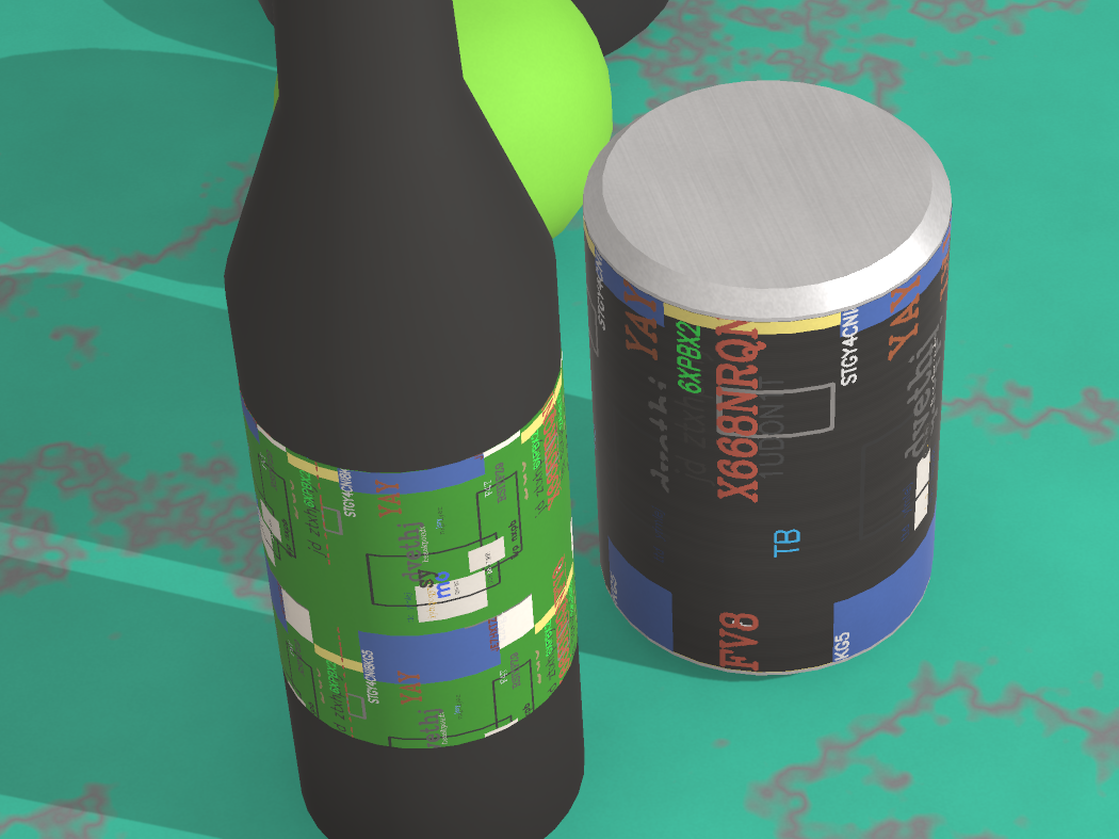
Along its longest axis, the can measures 126 millimeters.
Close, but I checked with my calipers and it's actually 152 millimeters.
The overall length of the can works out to 152 millimeters.
